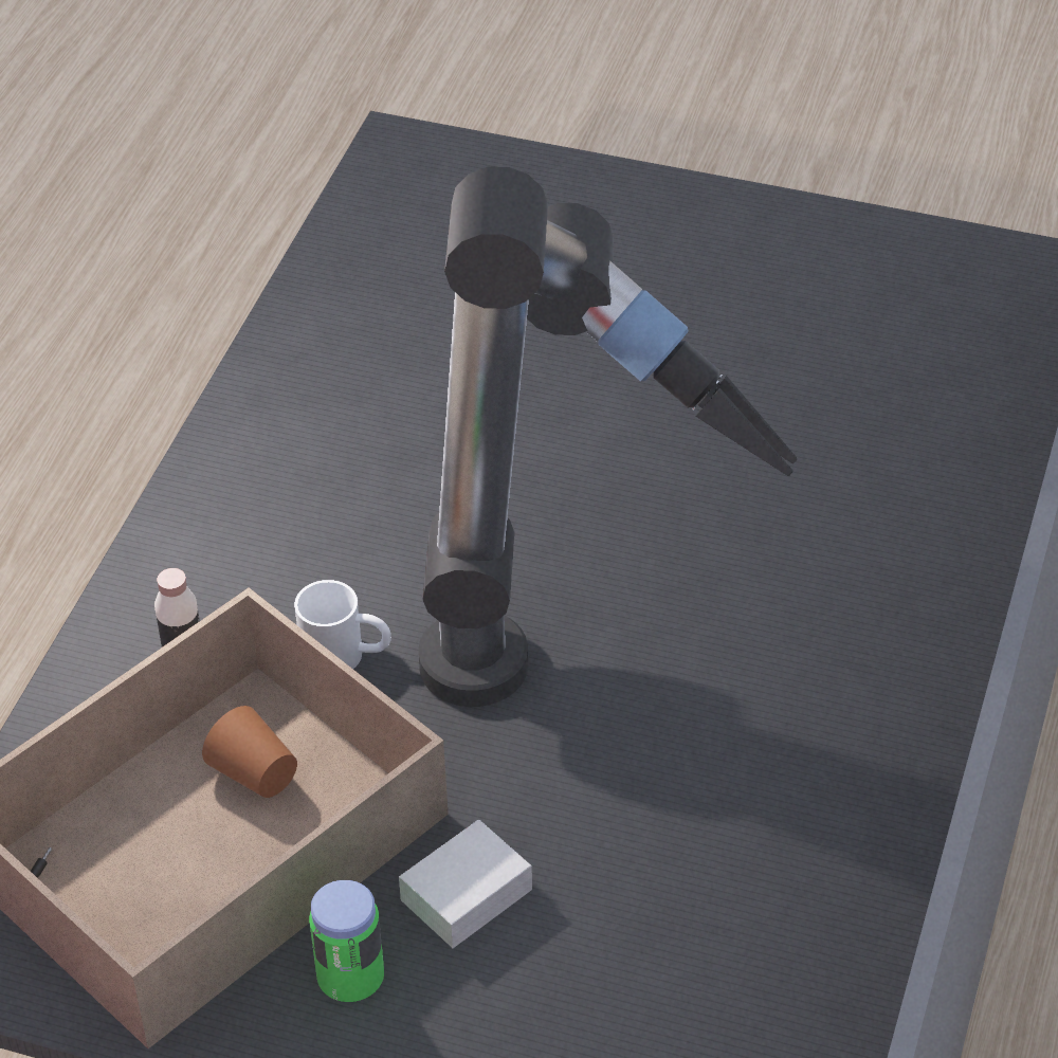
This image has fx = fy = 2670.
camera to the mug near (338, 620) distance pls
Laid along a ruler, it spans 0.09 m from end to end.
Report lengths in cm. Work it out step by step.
Real span ≈ 9.0 cm (as stated)
Edge pixels: (301, 589), (380, 651)
Span in the image = sqrt((380 - 301)^2 + (651 - 589)^2) = 100 px
Depth = focal length * real span / span in the image = 2670 * 9.0 / 100 = 240.3 cm
